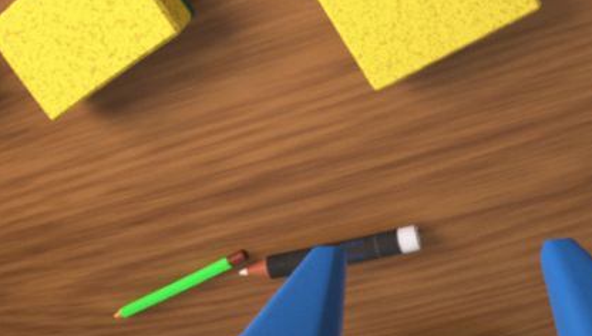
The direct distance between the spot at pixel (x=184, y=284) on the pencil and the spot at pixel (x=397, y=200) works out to 150 millimetres.
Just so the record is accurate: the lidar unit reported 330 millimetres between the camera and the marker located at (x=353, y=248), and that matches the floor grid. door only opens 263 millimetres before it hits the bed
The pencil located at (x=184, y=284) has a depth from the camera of 368 millimetres.
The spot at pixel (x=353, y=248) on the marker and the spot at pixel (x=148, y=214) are 127 millimetres apart.
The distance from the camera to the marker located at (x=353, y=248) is 330 millimetres.
